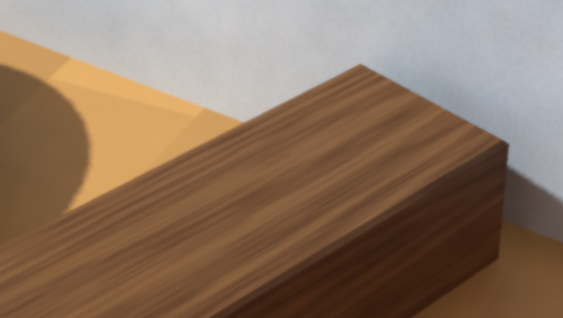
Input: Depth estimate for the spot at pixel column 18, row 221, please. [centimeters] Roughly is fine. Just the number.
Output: 27
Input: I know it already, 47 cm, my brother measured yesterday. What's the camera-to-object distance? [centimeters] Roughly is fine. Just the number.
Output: 47
